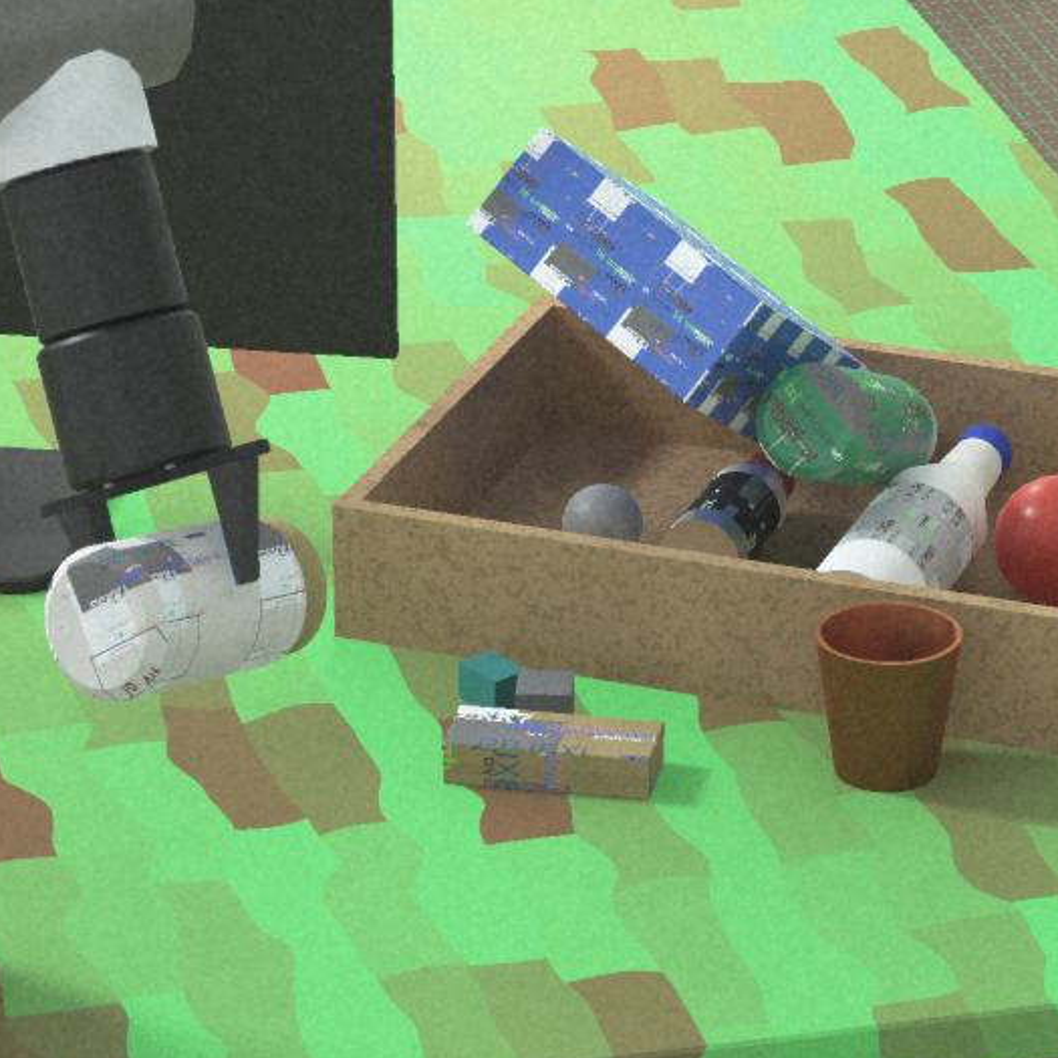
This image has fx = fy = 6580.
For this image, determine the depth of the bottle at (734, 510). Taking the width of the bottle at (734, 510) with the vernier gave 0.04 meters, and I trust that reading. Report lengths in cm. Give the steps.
Physical size ≈ 4.0 cm (from the question)
Edge pixels: (703, 491), (764, 541)
Size in the image = √((764 − 703)² + (541 − 491)²) = 79 px
Distance from the camera = focal length × physical size ÷ size in the image = 6580 × 4.0 ÷ 79 = 333.2 cm
